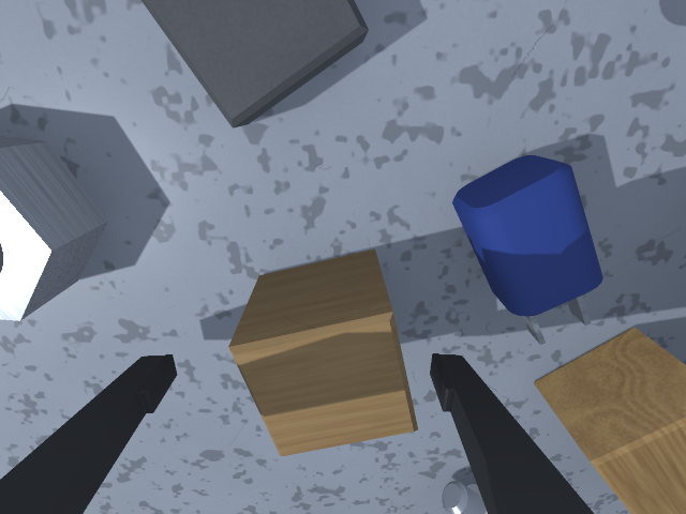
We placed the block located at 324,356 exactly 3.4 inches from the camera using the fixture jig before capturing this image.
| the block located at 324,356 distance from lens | 3.4 inches |
